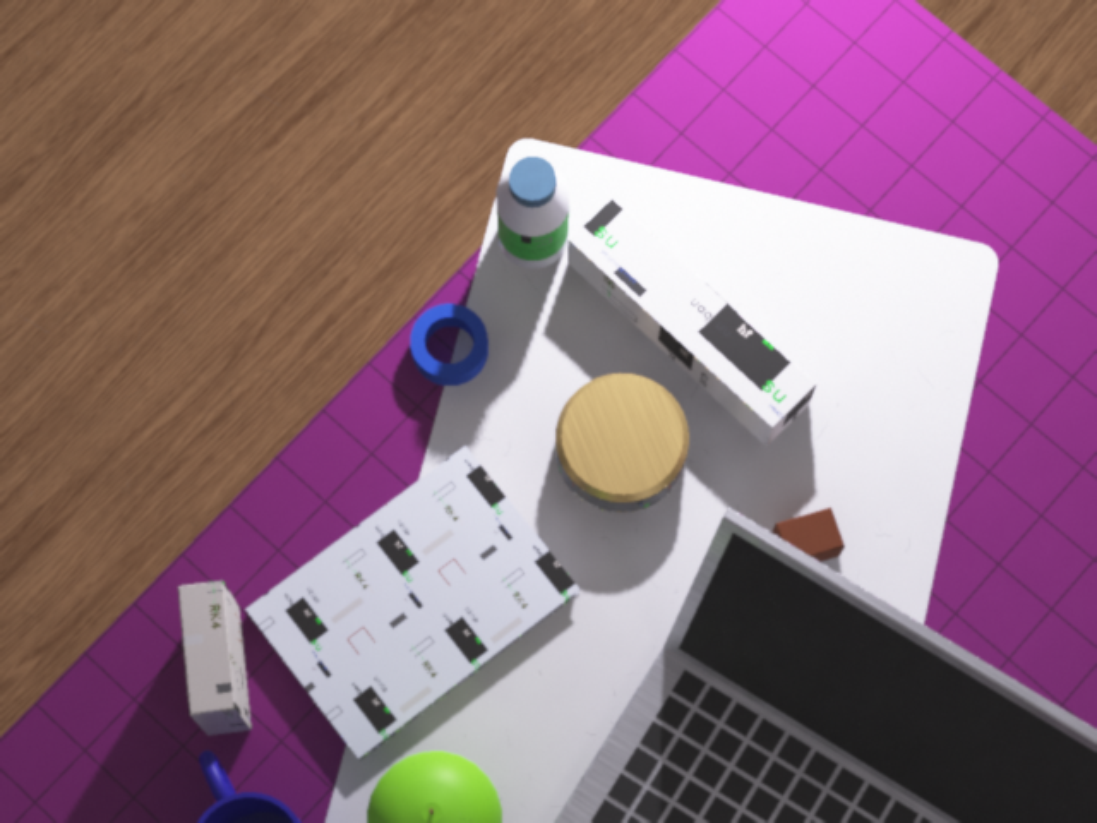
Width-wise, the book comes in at 0.12 metres.
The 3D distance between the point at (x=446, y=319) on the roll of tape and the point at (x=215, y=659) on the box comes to 0.28 metres.
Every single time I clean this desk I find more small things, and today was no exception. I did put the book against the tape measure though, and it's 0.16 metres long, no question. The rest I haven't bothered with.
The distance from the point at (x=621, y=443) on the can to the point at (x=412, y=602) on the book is 0.15 metres.
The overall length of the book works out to 0.16 metres.
